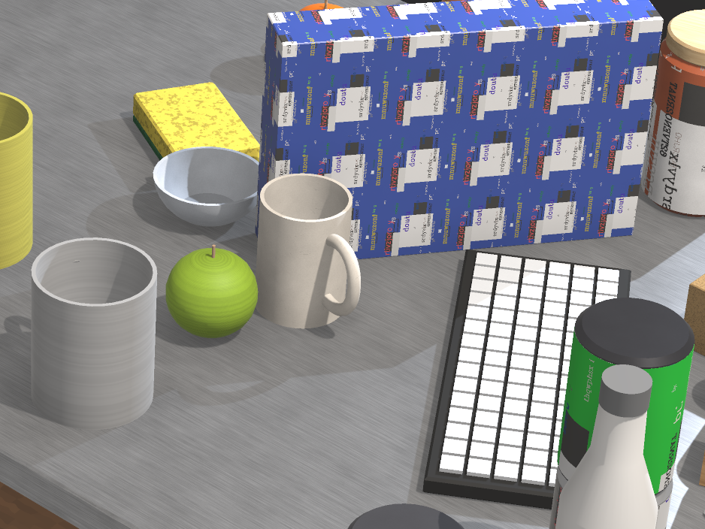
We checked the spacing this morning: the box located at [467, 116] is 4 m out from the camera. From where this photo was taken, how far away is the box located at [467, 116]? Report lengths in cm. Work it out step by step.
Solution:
Distance = 400.0 cm, as given
No estimate is needed, so the answer is 400.0 cm.
